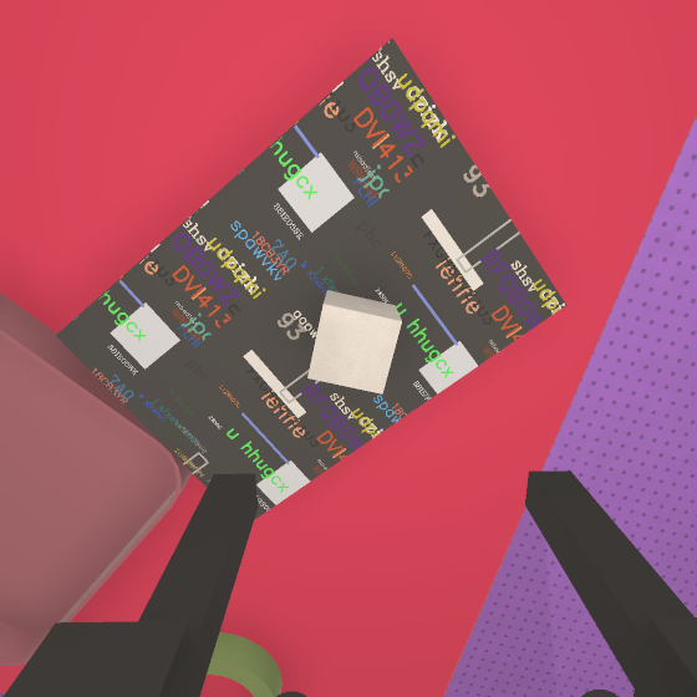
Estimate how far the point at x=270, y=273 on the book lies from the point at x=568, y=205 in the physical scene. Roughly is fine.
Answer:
about 18 cm
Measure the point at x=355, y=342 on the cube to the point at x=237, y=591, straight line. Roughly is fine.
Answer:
about 26 cm
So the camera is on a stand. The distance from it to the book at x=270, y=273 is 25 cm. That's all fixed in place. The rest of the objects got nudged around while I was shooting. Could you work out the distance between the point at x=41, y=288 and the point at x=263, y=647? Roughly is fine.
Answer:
about 32 cm
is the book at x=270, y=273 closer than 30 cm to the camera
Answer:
yes
